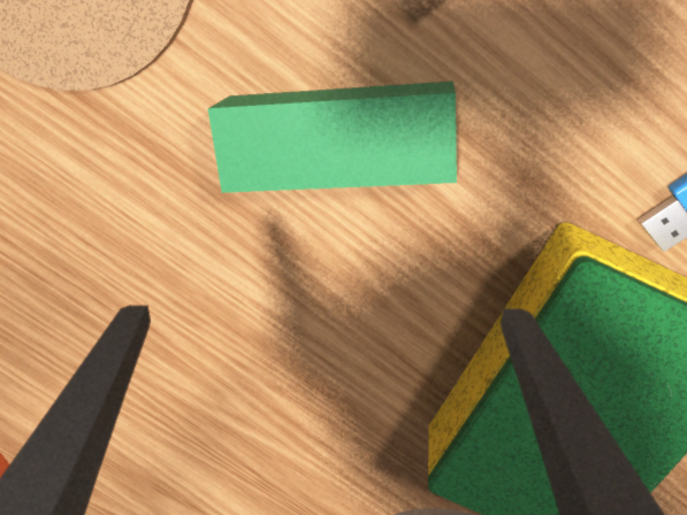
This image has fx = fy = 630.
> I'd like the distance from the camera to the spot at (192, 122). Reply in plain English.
Seen from the camera, the spot at (192, 122) lies at a depth of 20 cm.
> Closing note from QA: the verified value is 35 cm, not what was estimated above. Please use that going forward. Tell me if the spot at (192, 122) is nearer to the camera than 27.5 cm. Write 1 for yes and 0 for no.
0
